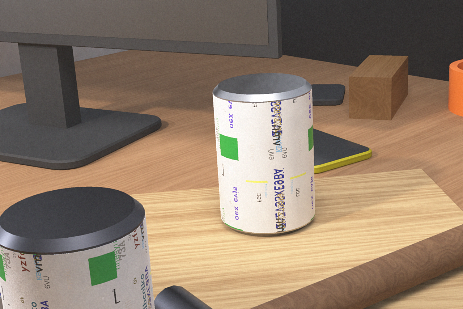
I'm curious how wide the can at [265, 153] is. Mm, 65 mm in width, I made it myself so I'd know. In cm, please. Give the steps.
Actual span = 6.5 cm, as given
So the width is 6.5 cm.
